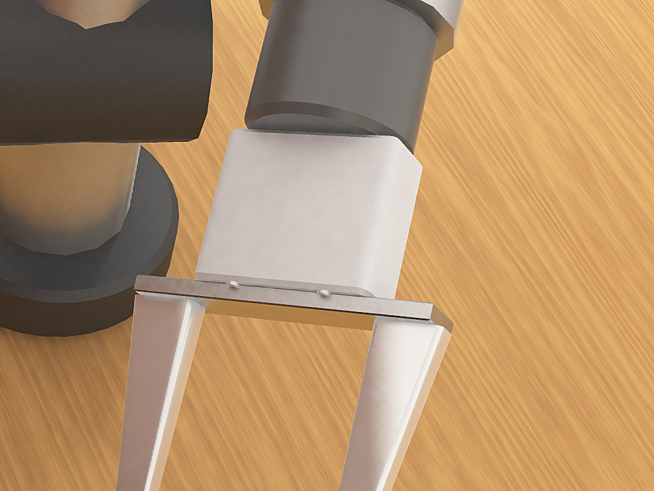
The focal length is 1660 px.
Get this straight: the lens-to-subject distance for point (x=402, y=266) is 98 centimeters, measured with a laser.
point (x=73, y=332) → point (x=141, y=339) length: 26 centimeters
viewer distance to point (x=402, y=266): 98 centimeters
